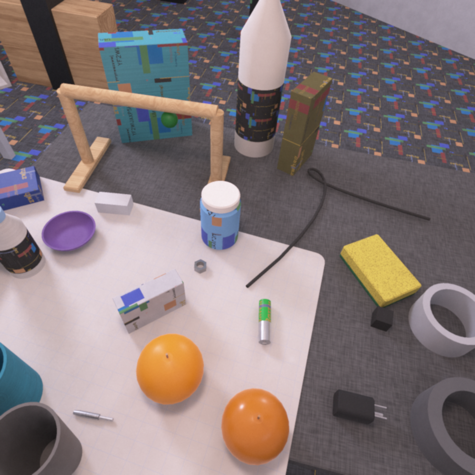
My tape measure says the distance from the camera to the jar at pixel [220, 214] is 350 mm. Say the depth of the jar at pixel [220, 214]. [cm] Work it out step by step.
Distance from the camera ≈ 35.0 cm, as given
No estimate is needed, so the answer is 35.0 cm.
